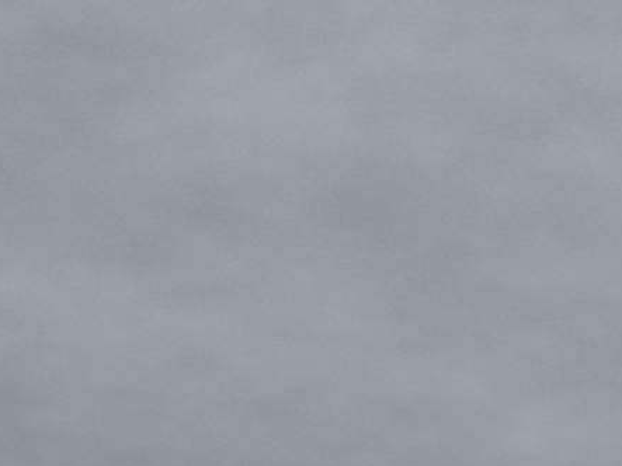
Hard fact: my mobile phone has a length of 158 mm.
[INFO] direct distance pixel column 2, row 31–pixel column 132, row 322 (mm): 111
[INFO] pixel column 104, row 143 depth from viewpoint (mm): 841
